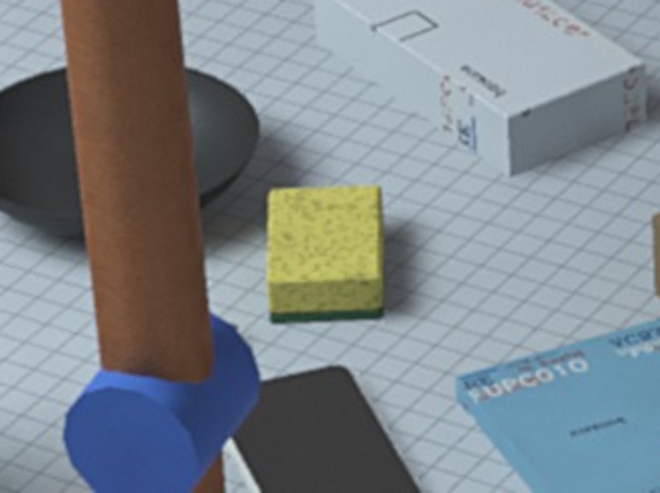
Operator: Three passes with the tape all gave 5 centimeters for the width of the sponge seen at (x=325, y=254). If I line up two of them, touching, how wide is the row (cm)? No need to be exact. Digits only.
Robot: 10
